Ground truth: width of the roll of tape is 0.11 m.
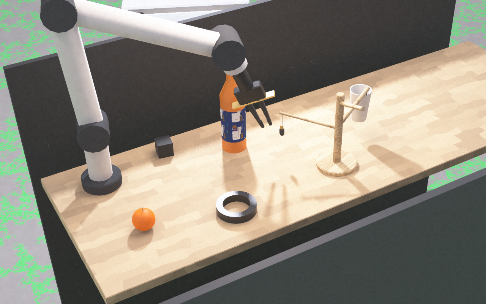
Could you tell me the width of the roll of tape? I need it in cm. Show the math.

True span = 11.0 cm (from the question)
So the width is 11.0 cm.
